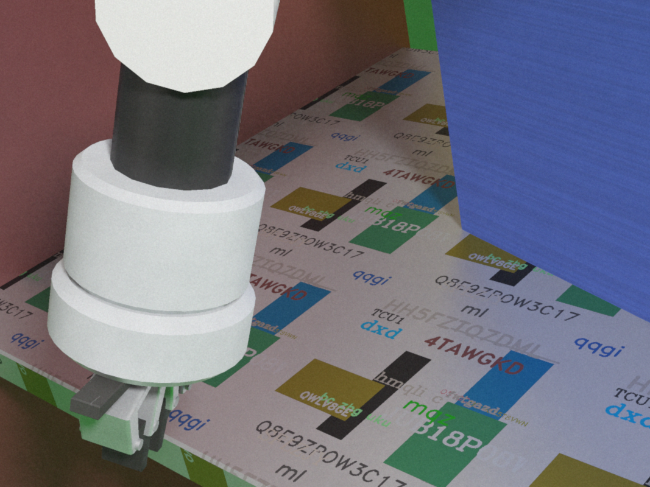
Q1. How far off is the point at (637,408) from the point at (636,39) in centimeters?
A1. roughly 19.9 cm

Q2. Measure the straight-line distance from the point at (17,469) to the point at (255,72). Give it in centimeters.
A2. roughly 41.3 cm

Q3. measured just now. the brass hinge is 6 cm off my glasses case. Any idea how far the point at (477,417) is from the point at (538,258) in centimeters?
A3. roughly 16 cm

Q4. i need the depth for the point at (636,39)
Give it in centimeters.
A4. roughly 57.6 cm

